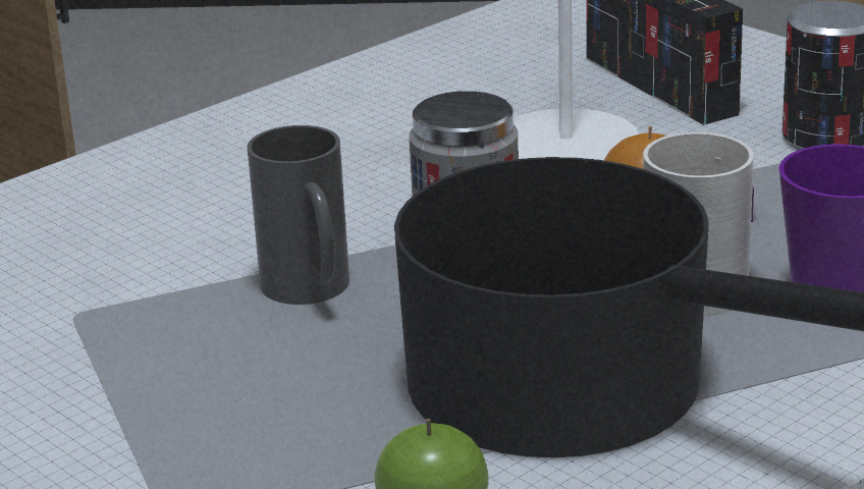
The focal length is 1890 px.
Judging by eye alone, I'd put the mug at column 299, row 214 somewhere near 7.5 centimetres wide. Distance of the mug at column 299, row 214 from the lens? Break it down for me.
Actual size ≈ 6.4 cm
Opposite edges: (254, 218), (344, 211)
Apparent size = √((344 - 254)² + (218 - 211)²) = 90 px
Depth = focal length × actual size / apparent size = 1890 × 6.4 / 90 = 134.4 cm
